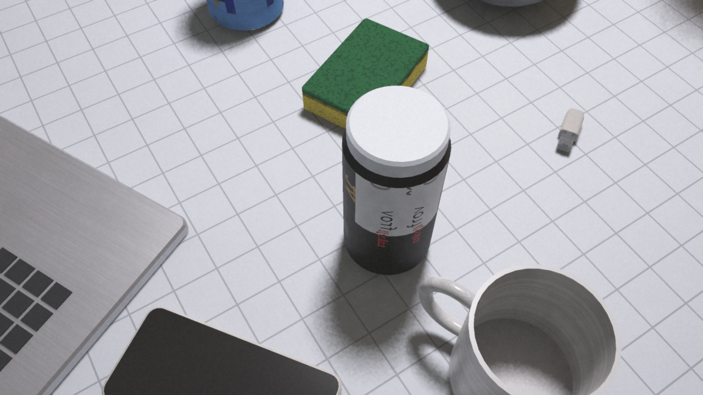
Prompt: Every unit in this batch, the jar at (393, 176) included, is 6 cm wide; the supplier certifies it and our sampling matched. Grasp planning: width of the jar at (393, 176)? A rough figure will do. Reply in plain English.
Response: The jar at (393, 176) has a width of 6 cm.

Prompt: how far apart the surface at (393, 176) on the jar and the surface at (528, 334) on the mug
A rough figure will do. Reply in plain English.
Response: Taking depth into account, the surface at (393, 176) on the jar and the surface at (528, 334) on the mug are 16 cm apart.

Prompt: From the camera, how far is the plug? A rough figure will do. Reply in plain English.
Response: The camera sees the plug at a depth of 49 cm.

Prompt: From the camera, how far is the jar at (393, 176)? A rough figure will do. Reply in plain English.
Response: Along the camera's viewing axis, the jar at (393, 176) is 33 cm out.

